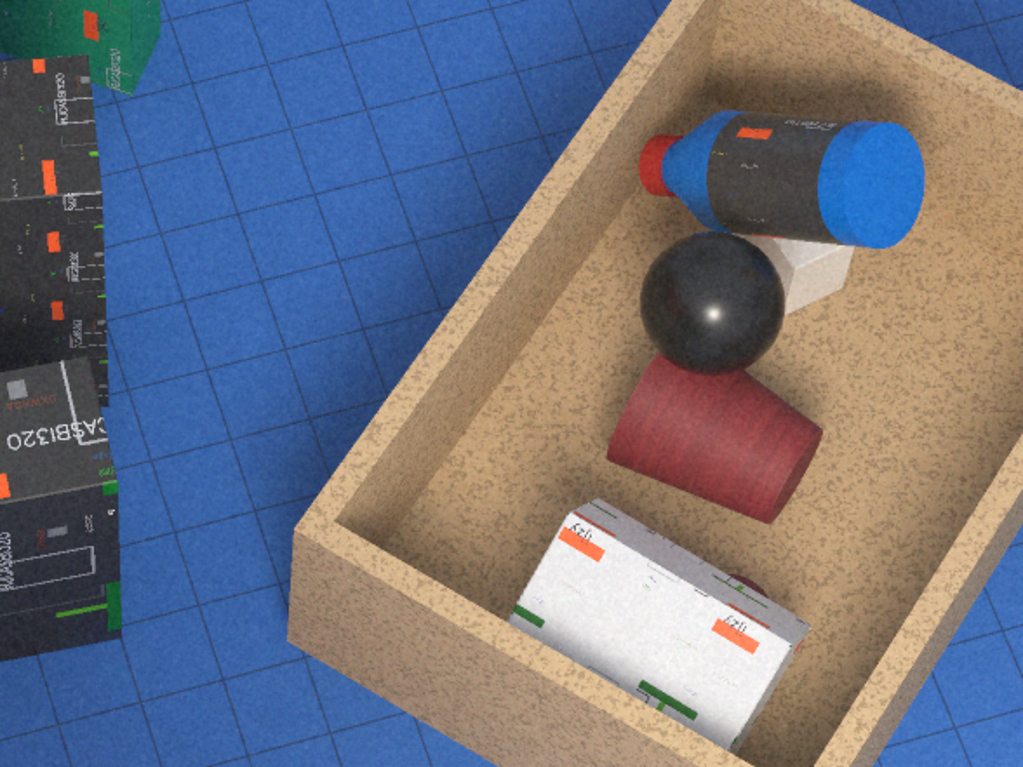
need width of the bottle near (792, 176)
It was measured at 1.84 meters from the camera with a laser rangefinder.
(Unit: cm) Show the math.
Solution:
Depth = 184.0 cm (from the question)
Edges: (776, 237), (787, 114)
Apparent span = √((787 - 776)² + (237 - 114)²) = 123 px
Focal length ≈ 3960 px
True span = depth × apparent span / focal length = 184.0 × 123 / 3960 = 5.7 cm
